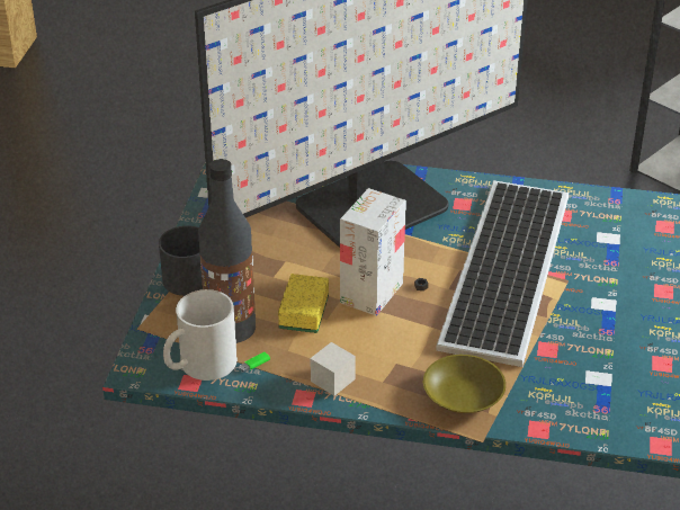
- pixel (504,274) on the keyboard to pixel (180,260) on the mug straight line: 0.5 m
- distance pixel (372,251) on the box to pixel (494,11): 0.5 m
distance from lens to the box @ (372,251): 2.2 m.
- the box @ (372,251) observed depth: 2.2 m
